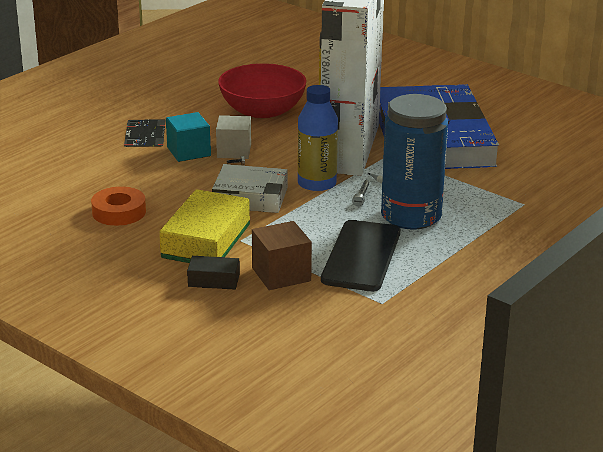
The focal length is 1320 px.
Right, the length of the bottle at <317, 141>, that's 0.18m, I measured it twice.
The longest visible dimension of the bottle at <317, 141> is 0.18m.
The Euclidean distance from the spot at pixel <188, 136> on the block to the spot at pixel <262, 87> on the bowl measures 0.3m.
